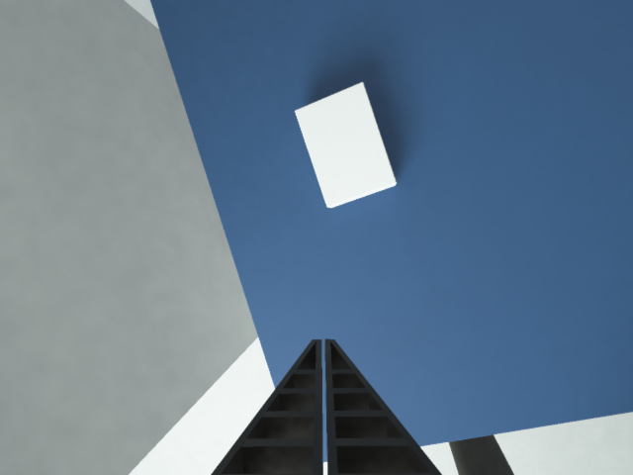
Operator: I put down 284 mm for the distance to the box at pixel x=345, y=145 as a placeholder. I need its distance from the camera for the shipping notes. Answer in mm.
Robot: 342
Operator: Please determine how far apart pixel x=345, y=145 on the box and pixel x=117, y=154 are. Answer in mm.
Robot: 641
